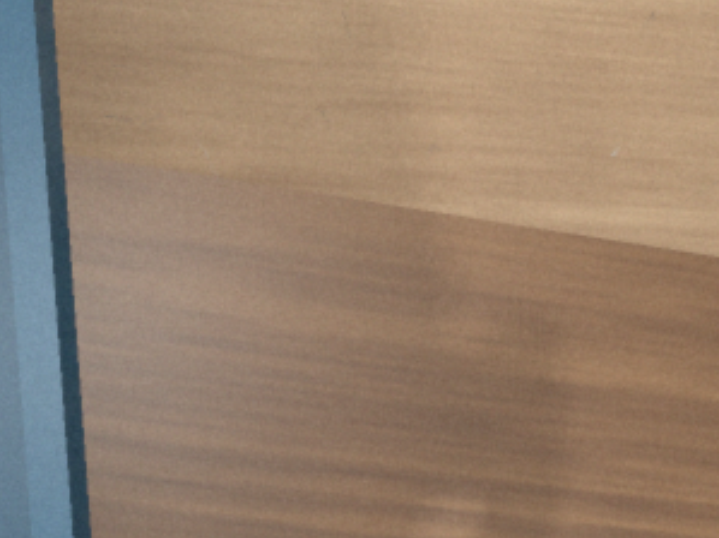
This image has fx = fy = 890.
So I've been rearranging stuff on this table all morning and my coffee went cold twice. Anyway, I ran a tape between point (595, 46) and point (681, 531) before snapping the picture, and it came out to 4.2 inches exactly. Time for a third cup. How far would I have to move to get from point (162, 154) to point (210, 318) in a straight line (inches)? 1.3 inches
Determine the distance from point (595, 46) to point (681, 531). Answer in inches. 4.2 inches
